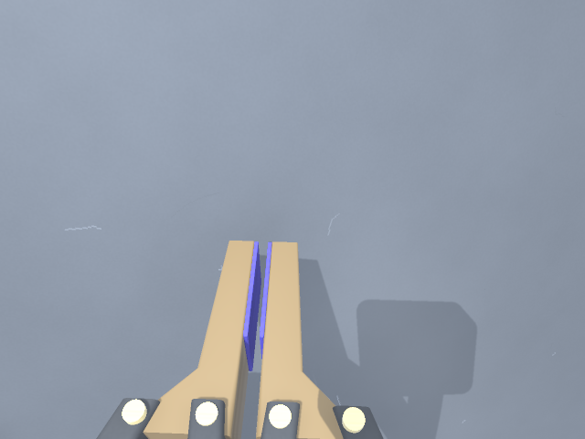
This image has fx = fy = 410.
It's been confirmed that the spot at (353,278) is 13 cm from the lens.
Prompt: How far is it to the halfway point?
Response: 6.5 cm.

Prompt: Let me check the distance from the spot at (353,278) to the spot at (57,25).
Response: 10 cm.

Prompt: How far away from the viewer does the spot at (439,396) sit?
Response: 16.6 cm.

